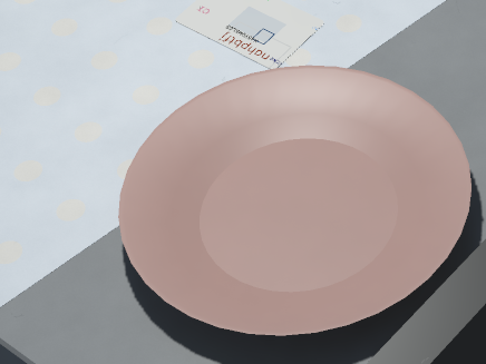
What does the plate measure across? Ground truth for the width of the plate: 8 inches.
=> 8 inches
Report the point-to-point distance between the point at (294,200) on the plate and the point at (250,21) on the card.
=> 6.4 inches
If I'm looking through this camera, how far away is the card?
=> 46 inches
